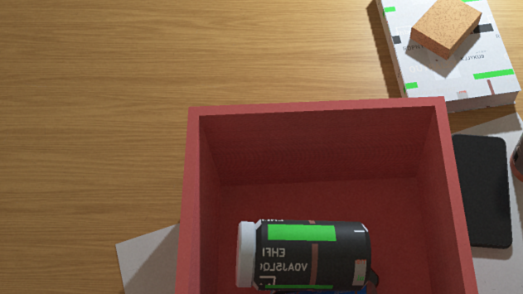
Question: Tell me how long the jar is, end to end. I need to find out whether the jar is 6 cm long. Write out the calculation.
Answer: Distance from the camera ≈ 59.7 cm
Edge pixels: (236, 254), (371, 255)
Size in pixels = √((371 − 236)² + (255 − 254)²) = 135 px
Focal length ≈ 650 px
Actual size = distance from the camera × size in pixels ÷ focal length = 59.7 × 135 ÷ 650 = 12.4 cm
